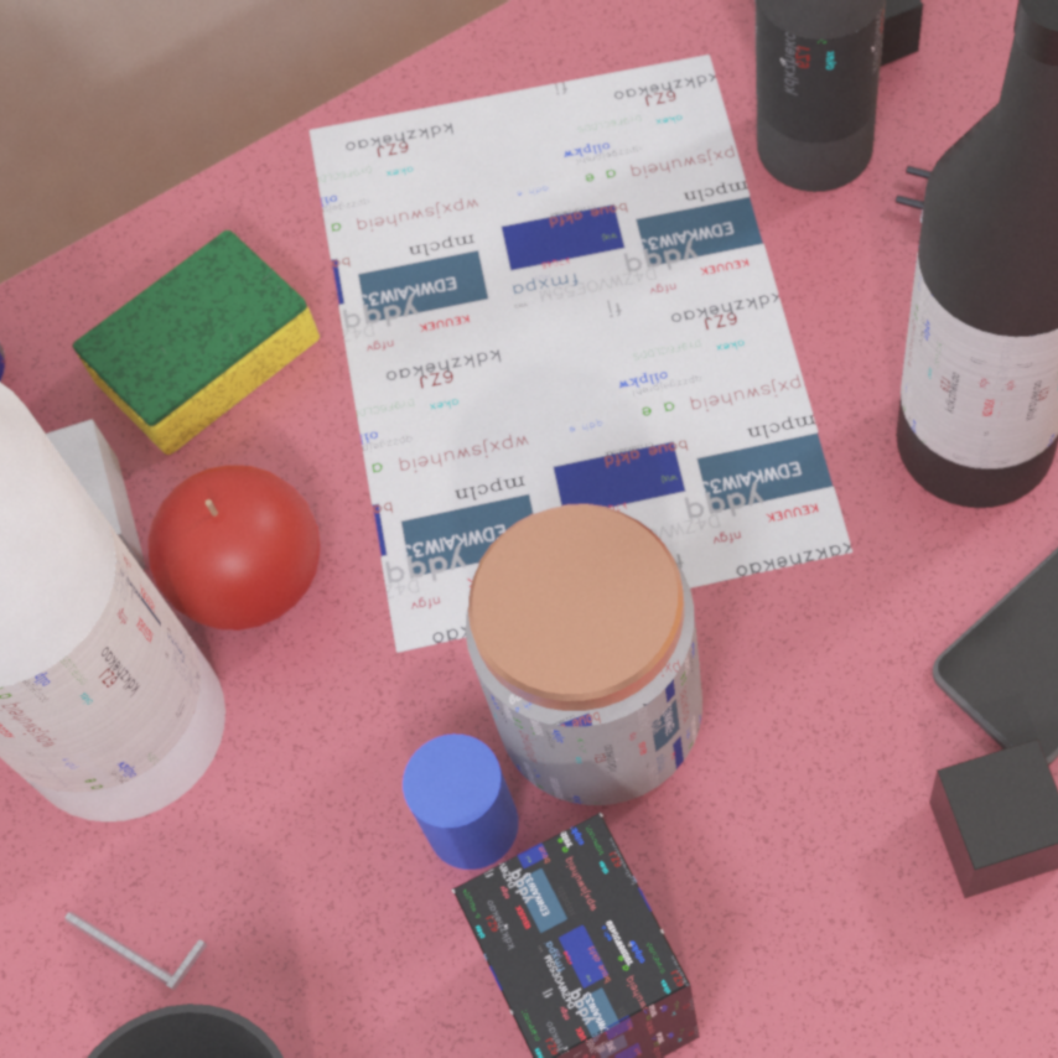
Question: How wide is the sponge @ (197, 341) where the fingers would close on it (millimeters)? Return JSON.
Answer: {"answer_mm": 95}

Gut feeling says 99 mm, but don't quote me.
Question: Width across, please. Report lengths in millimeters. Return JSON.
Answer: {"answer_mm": 95}

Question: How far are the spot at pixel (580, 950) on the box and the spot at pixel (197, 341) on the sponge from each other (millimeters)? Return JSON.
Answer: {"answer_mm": 363}

